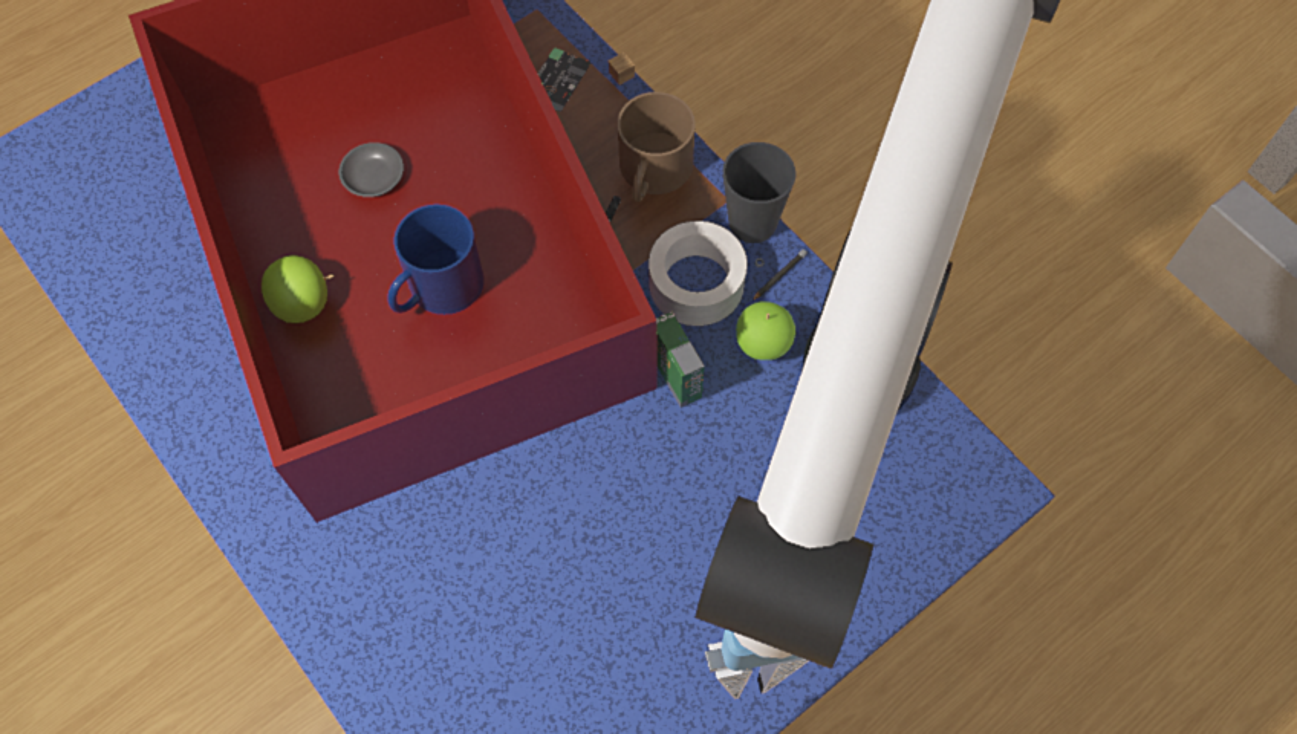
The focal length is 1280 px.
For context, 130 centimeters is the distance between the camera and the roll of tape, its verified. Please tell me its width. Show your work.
Distance = 130.0 cm (your figure)
Edges: (650, 273), (744, 273)
Size in pixels = 744 - 650 = 94 px
Actual size = distance * size in pixels / focal length = 130.0 * 94 / 1280 = 9.5 cm
